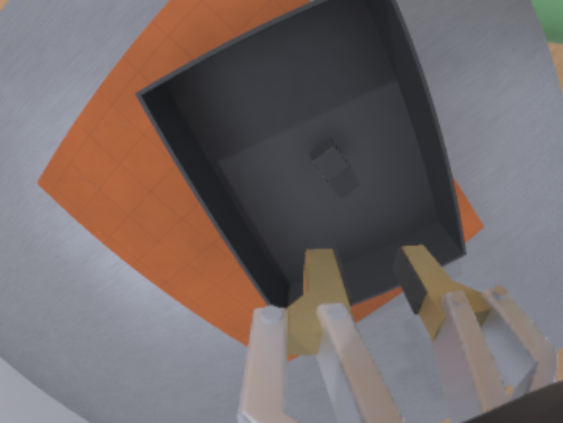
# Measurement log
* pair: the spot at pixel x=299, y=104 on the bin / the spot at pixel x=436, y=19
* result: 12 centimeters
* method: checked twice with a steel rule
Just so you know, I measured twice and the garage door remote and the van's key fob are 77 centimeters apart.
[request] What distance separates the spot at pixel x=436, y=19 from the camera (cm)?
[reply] 19.7 cm
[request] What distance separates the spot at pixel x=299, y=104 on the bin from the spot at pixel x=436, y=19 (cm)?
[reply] 12 cm
